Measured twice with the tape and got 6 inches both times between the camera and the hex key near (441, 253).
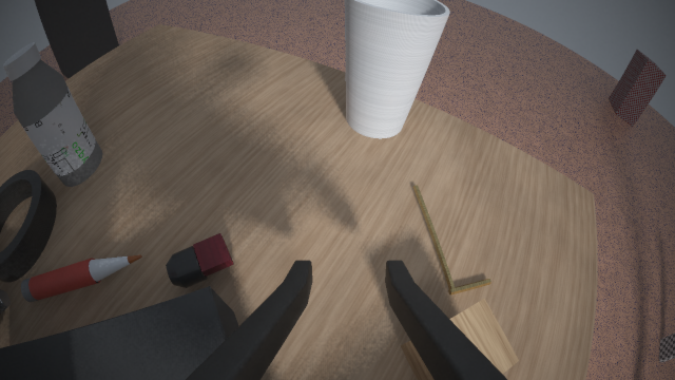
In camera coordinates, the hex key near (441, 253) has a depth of 6 inches.
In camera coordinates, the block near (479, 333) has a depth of 3.9 inches.
